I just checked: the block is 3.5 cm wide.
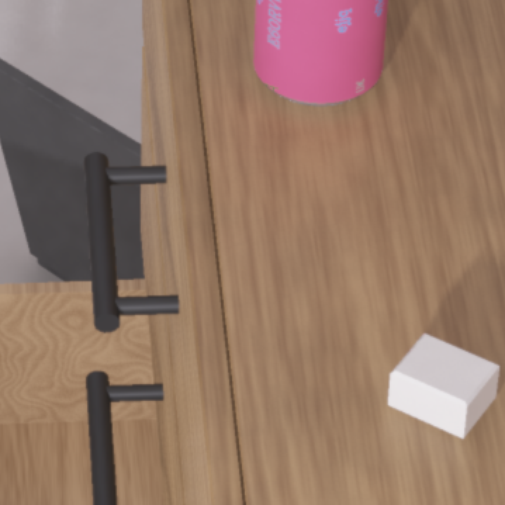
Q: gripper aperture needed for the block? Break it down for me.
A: Actual size ≈ 3.5 cm (given)
So the width is 3.5 cm.
